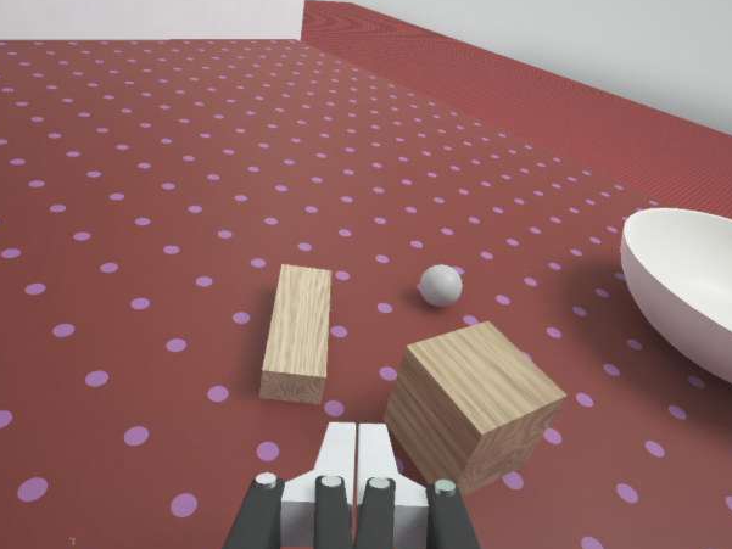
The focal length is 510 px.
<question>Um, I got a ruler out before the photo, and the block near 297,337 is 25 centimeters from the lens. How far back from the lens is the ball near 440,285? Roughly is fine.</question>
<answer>31 centimeters.</answer>
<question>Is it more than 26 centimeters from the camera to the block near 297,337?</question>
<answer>No.</answer>
